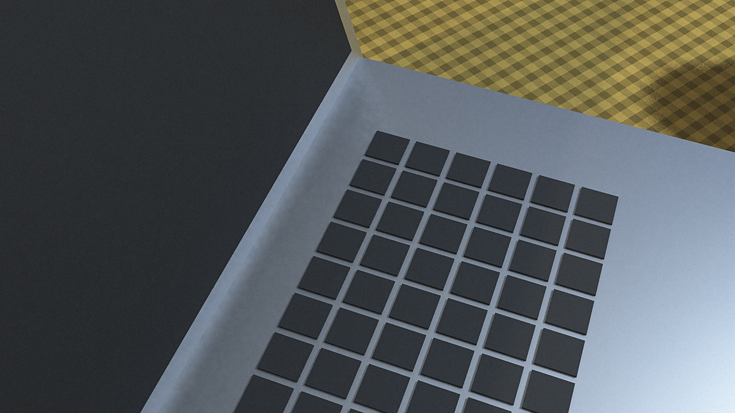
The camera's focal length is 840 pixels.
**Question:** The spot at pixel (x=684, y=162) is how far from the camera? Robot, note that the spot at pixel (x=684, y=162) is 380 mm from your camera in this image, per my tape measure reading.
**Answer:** 380 mm.

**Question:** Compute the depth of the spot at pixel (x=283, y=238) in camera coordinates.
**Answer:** Approximately 349 mm.

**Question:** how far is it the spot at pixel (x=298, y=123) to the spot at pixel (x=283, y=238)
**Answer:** Approximately 55 mm.

